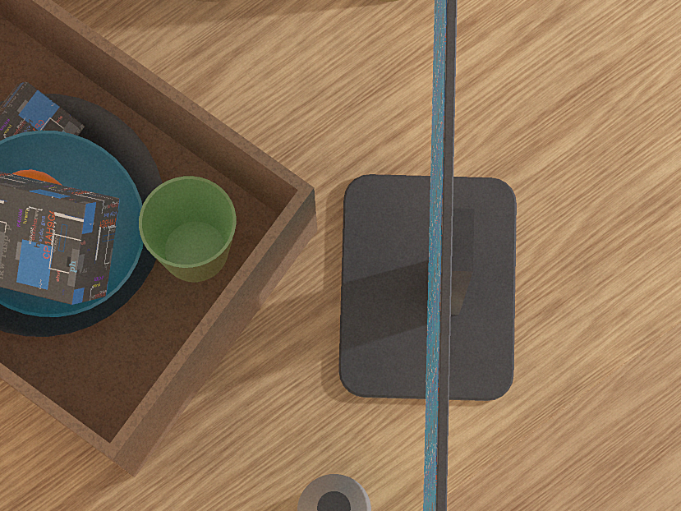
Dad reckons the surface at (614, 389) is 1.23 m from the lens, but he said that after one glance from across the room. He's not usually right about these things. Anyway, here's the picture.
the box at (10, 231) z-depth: 2.09 m
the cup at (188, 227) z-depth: 2.3 m
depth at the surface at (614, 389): 3 m
